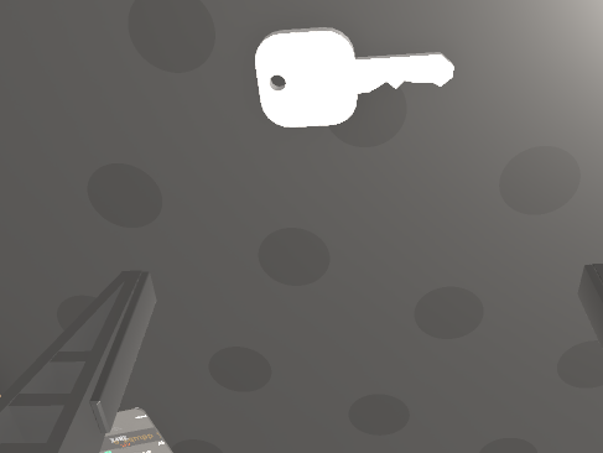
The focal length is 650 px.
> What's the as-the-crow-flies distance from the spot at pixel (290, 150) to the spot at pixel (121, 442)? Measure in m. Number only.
0.135
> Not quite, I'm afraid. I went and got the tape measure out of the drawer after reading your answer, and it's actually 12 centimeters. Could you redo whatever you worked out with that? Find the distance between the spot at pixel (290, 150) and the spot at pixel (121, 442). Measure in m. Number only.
0.12
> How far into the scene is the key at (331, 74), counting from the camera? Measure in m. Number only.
0.135
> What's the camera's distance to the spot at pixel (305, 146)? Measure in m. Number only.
0.148
